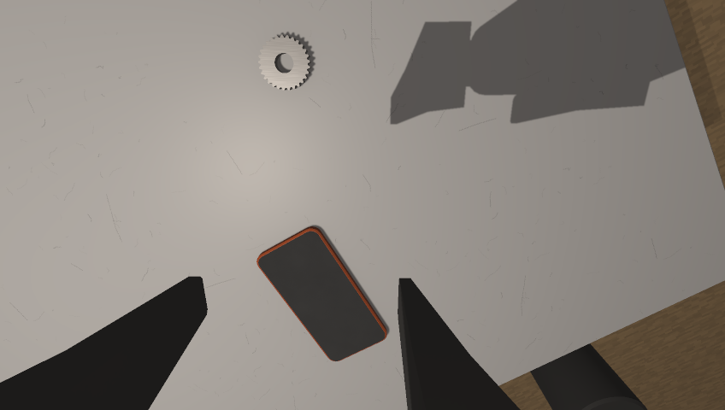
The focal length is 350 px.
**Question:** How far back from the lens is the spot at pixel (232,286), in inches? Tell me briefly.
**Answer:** Roughly 14 inches.

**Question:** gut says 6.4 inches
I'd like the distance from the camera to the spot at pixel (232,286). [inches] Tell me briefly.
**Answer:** Looks like 14 inches.

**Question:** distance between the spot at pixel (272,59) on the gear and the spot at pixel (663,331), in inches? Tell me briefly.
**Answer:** Looks like 75.2 inches.

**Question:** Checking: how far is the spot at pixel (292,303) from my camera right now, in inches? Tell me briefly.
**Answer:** 13.9 inches from the camera.

